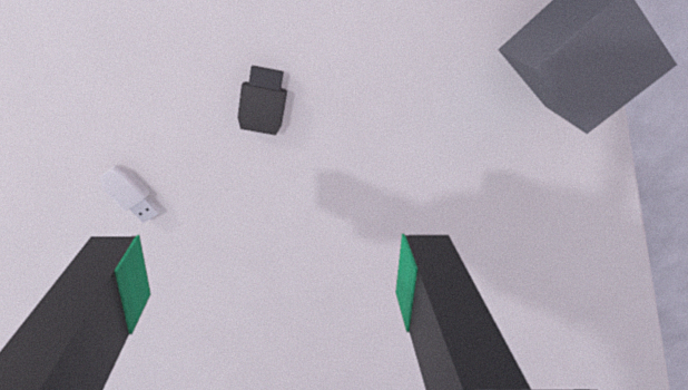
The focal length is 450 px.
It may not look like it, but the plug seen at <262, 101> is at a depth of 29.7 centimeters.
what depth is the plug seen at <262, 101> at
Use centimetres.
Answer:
29.7 cm.
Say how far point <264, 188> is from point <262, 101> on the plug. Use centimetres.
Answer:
Approximately 7.1 cm.
